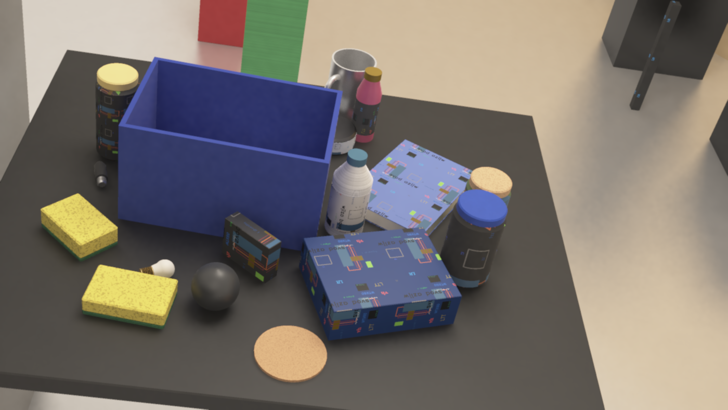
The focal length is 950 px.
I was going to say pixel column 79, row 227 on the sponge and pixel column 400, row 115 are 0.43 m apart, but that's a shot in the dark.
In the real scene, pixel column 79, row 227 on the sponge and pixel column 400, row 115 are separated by 0.68 m, point to point.
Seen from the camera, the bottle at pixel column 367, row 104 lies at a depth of 1.65 m.
